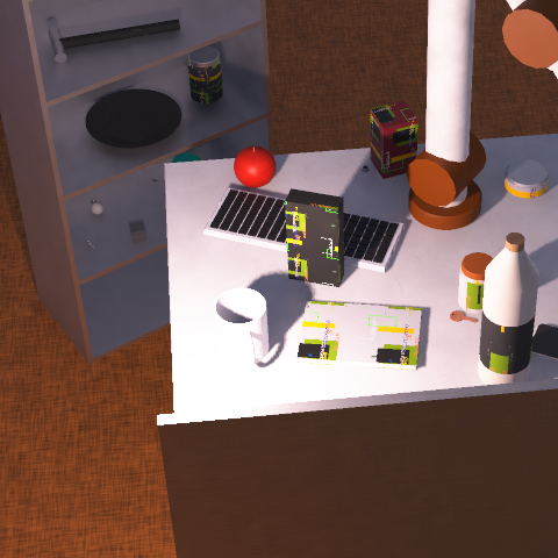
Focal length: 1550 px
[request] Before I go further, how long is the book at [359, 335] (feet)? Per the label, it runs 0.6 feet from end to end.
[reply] 0.6 feet
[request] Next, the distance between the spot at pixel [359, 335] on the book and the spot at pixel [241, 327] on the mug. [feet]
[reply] 0.7 feet
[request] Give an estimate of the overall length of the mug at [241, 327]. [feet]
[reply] 0.4 feet
